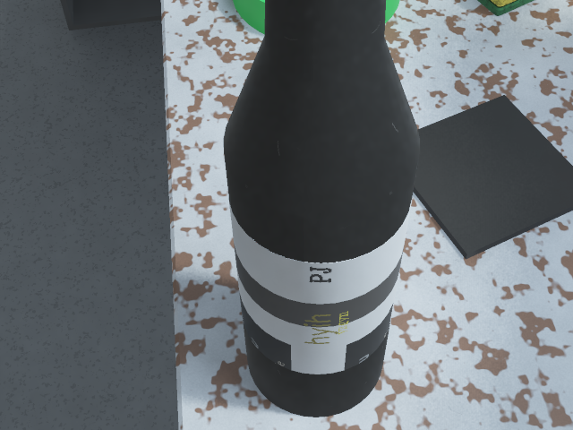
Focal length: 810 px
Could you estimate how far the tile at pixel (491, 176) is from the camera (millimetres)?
412 millimetres
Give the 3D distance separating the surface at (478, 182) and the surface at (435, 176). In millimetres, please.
22 millimetres
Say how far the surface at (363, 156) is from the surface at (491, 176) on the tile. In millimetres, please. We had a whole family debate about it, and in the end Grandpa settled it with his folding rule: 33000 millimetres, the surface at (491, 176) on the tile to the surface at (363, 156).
33000 millimetres can't be right. It looks like about 208 millimetres.
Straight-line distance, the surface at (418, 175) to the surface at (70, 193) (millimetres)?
1254 millimetres
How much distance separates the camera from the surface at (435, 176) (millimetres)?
413 millimetres
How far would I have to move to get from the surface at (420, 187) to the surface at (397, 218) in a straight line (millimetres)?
164 millimetres
